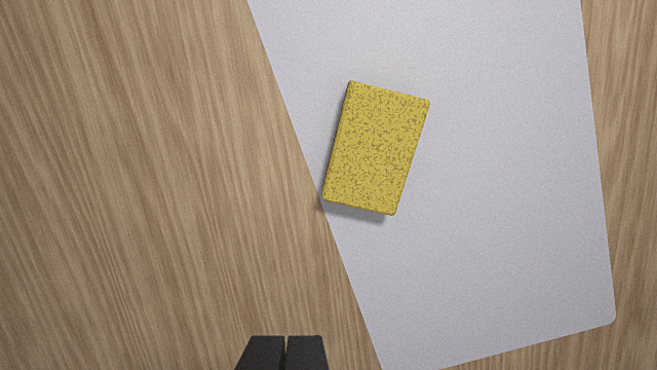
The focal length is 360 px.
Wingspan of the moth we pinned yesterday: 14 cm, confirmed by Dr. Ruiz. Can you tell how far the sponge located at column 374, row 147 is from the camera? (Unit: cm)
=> 27.8 cm, roughly.
